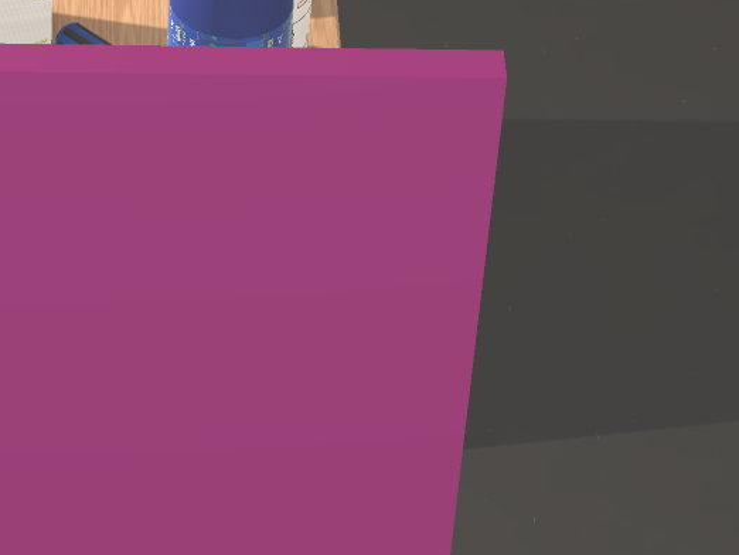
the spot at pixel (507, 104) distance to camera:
4.06 m
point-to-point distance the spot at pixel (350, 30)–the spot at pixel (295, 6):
1.5 m
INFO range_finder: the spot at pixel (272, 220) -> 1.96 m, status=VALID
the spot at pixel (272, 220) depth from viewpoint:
1.96 m
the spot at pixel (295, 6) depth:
2.63 m
